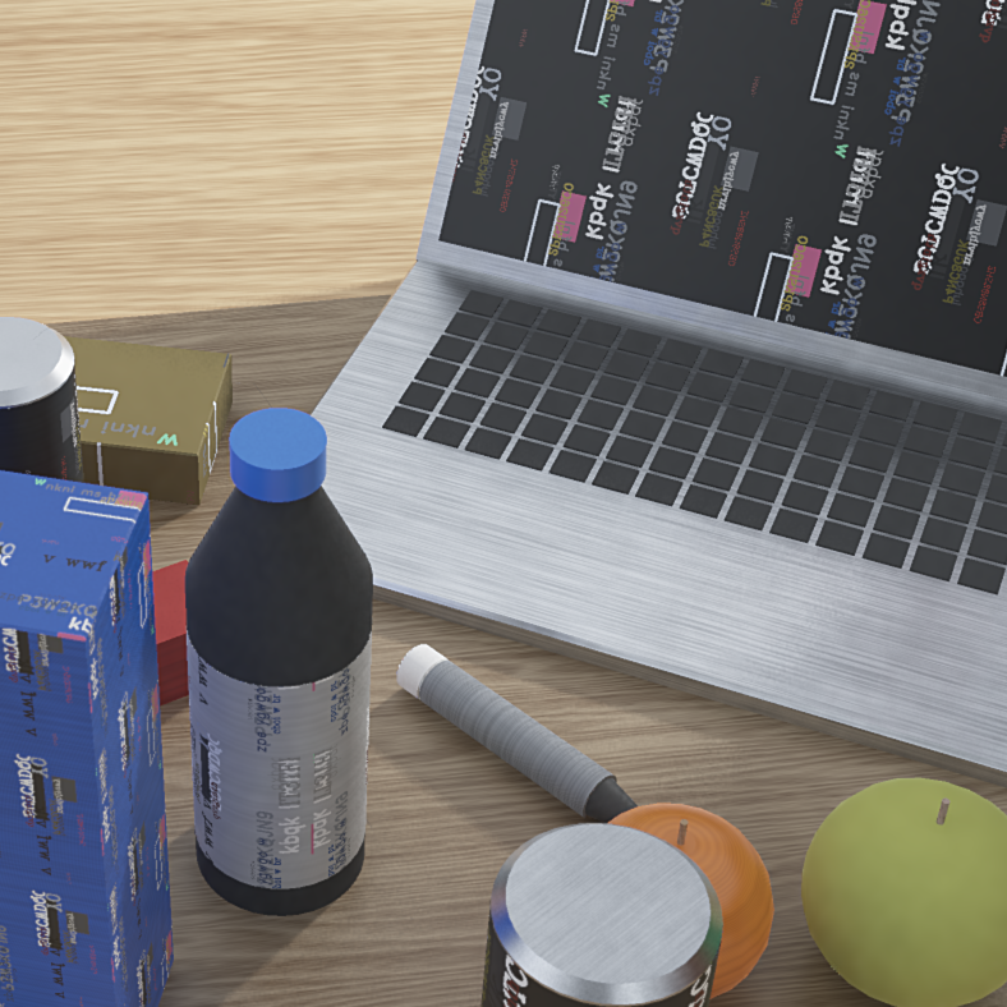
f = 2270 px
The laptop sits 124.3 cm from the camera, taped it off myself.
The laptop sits 124.3 cm from the camera.
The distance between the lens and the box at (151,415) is 118.4 cm.
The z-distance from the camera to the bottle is 88.2 cm.
